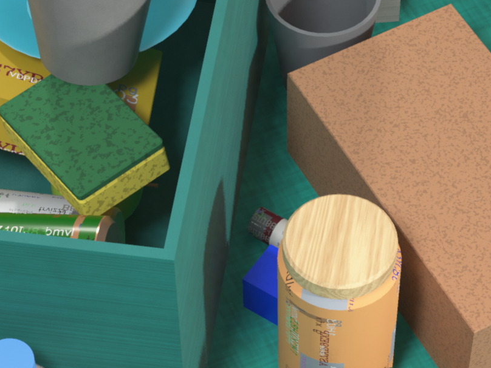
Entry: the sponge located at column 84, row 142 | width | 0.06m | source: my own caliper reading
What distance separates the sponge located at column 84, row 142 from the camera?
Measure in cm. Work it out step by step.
Physical span ≈ 6.0 cm (from the question)
Edge pixels: (44, 174), (123, 101)
Span in pixels = √((123 - 44)² + (174 - 101)²) = 108 px
Focal length ≈ 1930 px
Depth = focal length × physical span / span in pixels = 1930 × 6.0 / 108 = 107.2 cm
